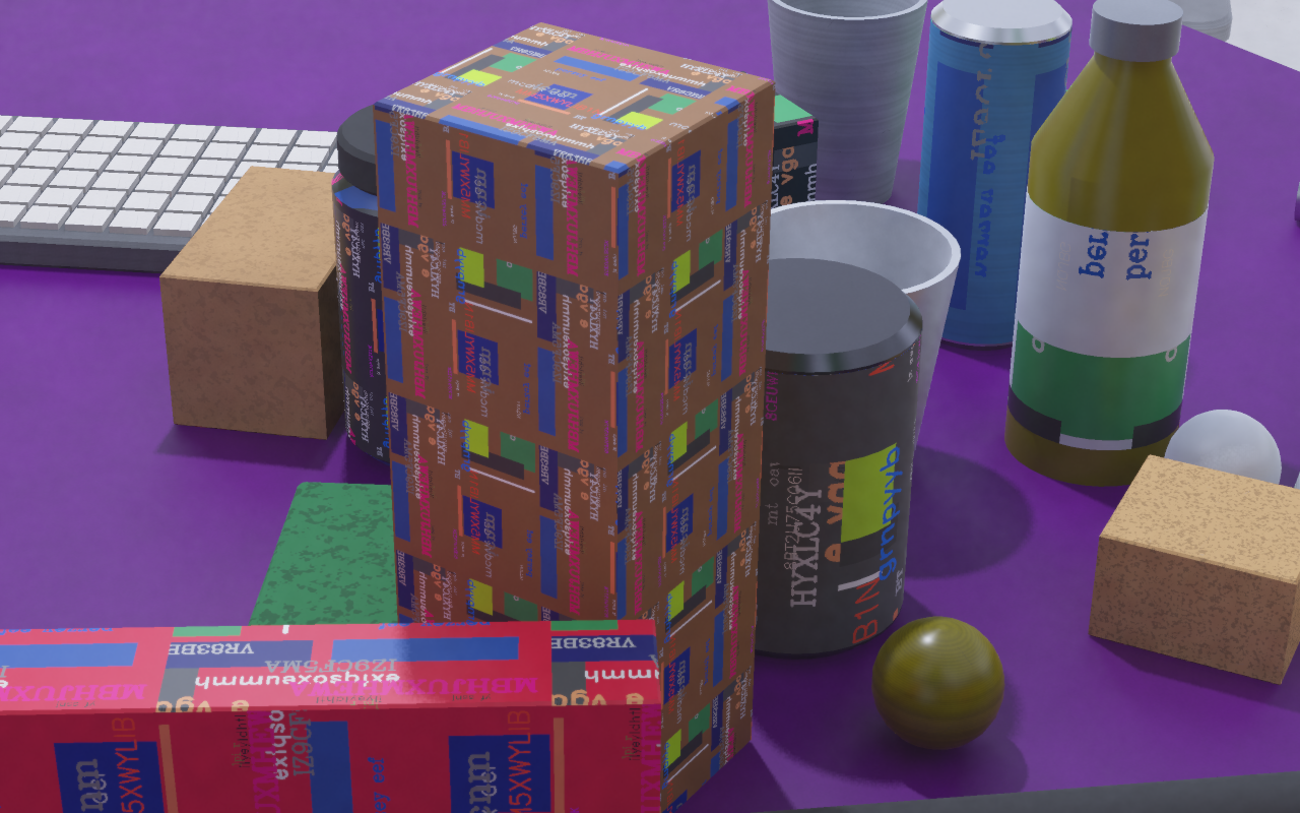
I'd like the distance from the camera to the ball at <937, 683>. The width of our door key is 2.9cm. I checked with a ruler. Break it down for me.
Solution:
Actual size ≈ 3.9 cm
Endpoints: (890, 635), (985, 730)
Size in pixels = √((985 − 890)² + (730 − 635)²) = 134 px
Focal length ≈ 2450 px
Distance from the camera = focal length × actual size ÷ size in pixels = 2450 × 3.9 ÷ 134 = 71.3 cm
